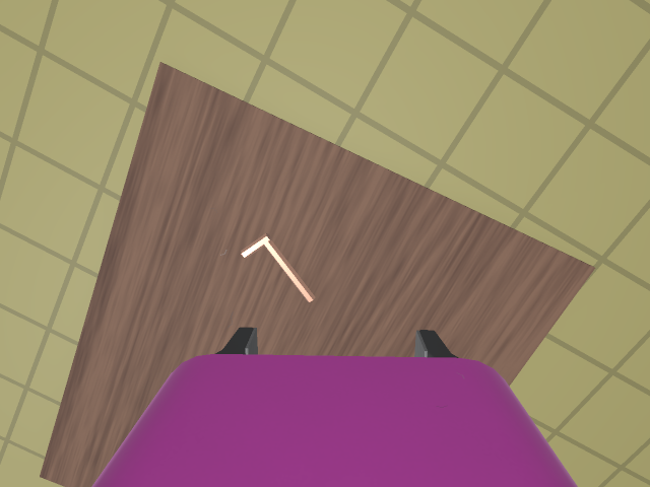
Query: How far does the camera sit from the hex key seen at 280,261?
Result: about 19 centimetres
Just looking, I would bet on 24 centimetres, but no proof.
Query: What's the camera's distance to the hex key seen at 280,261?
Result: about 19 centimetres
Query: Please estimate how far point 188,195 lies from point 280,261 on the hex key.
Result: about 5.4 centimetres
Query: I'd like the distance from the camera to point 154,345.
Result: about 21.4 centimetres
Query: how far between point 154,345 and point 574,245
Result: about 22 centimetres
